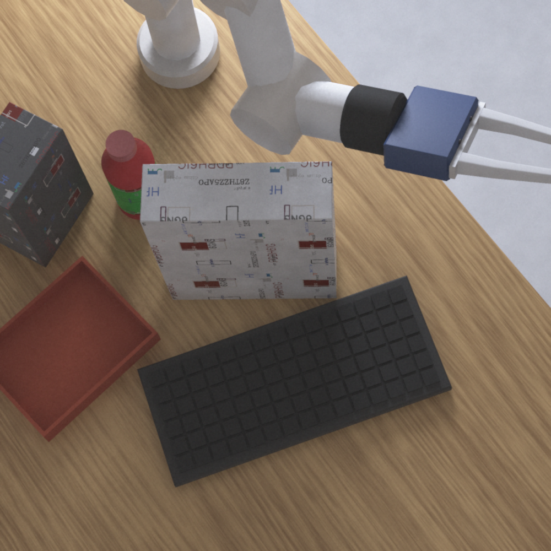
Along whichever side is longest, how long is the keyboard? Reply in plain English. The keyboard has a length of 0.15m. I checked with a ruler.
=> The longest visible dimension of the keyboard is 0.15m.
